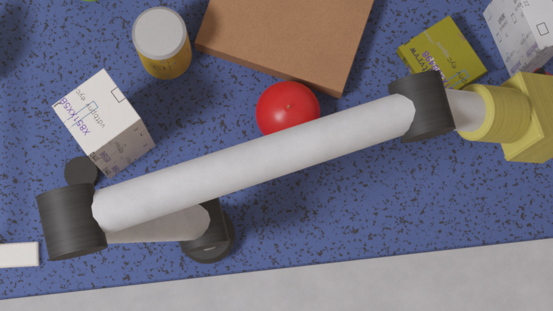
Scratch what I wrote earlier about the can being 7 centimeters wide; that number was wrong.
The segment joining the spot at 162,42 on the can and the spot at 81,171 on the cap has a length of 20 centimeters.
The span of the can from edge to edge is 6 centimeters.
